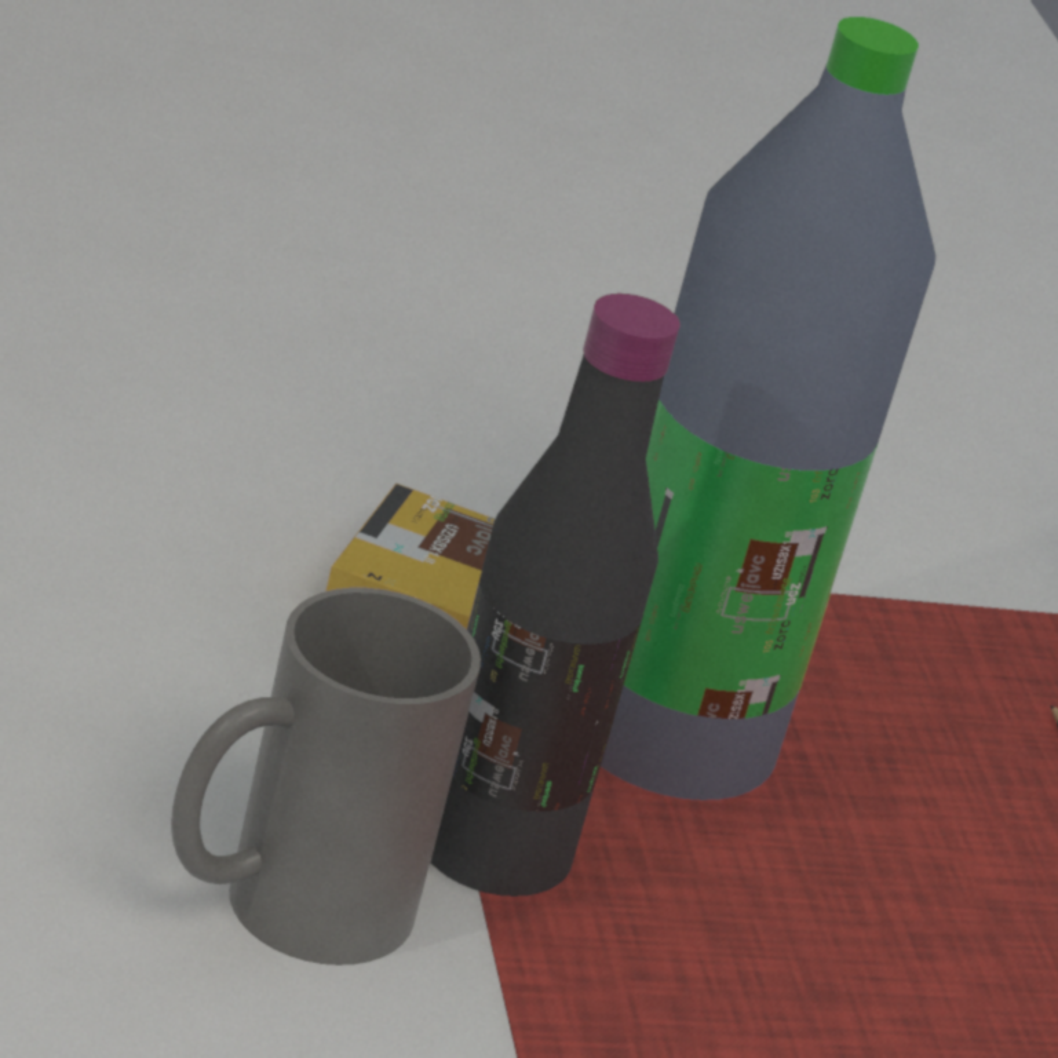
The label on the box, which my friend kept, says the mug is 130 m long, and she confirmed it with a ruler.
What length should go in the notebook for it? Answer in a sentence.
I think there's been a mix-up: it looks like 130 mm, not 130 m.

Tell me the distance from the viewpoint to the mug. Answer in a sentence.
It's about 1087 mm away.

